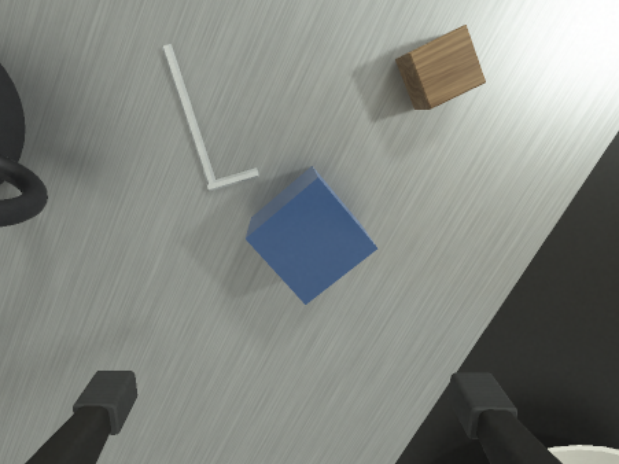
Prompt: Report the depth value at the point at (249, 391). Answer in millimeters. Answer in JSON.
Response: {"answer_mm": 261}

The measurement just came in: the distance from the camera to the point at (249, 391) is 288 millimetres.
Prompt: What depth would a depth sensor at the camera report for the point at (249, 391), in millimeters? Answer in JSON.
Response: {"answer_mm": 288}

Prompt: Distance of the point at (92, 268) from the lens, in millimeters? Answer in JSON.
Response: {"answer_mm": 261}

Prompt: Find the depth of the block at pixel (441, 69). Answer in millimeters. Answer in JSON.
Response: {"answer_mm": 219}

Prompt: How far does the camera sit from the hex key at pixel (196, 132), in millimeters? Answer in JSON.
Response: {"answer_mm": 241}

